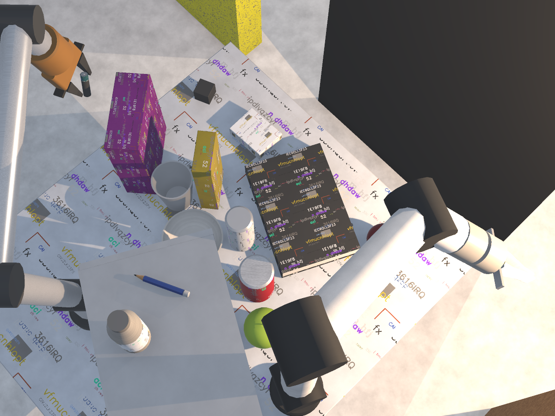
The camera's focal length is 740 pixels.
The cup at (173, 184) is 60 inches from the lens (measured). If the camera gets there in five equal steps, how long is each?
12 inches
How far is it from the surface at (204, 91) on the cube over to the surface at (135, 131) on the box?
approximately 11.2 inches
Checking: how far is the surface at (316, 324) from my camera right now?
approximately 33.1 inches
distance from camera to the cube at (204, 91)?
approximately 61.9 inches
